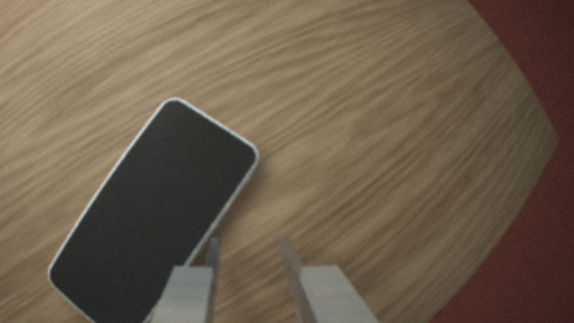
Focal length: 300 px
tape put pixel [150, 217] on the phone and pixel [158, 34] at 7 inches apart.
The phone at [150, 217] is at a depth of 8 inches.
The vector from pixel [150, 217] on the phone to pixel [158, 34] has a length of 7 inches.
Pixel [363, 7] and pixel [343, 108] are 5 inches apart.
